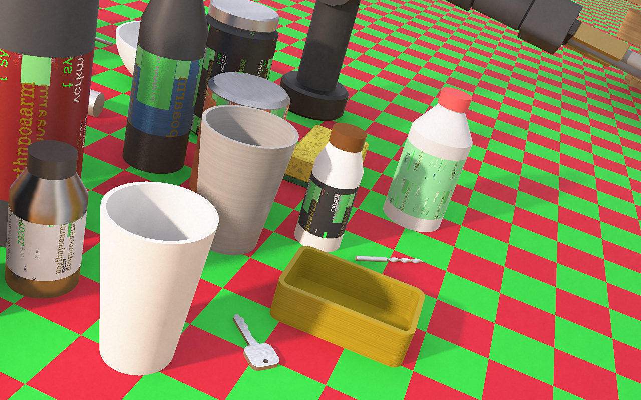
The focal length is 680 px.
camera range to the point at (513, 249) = 28in
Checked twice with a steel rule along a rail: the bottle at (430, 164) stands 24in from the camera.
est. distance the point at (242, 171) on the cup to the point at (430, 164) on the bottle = 8in
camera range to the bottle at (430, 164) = 24in
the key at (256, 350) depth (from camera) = 17in
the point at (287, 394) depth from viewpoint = 16in
